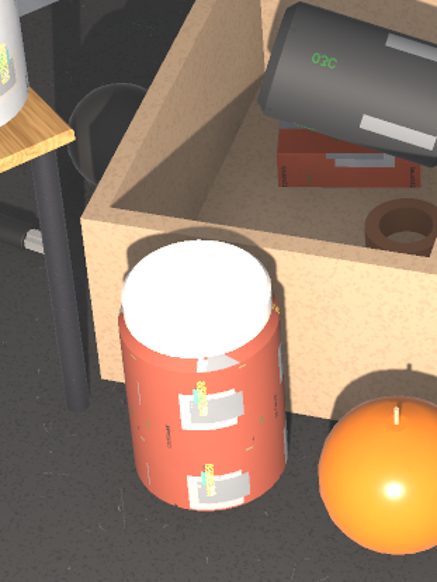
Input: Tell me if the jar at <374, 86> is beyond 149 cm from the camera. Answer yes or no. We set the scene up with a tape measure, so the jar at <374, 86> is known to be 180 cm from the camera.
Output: Yes.
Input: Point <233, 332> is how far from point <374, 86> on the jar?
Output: Approximately 32 cm.
